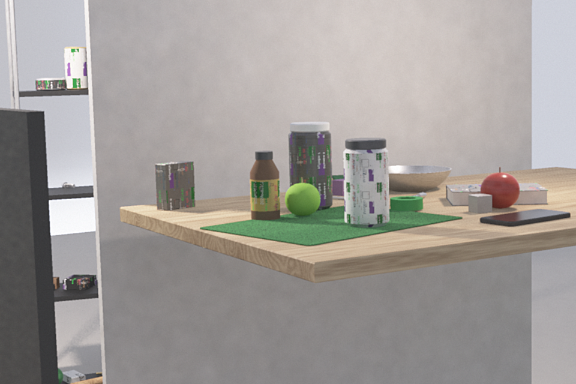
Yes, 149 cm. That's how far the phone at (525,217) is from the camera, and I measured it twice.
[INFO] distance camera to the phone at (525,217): 149 cm
